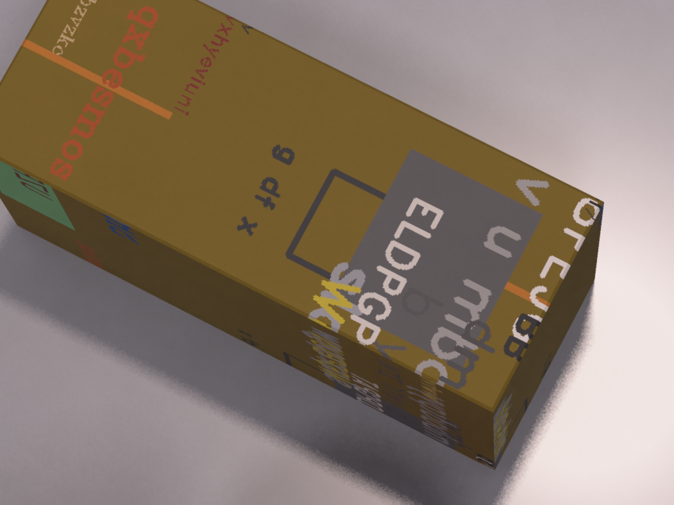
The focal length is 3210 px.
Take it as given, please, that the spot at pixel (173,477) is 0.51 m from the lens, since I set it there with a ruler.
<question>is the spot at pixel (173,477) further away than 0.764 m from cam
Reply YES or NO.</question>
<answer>NO</answer>
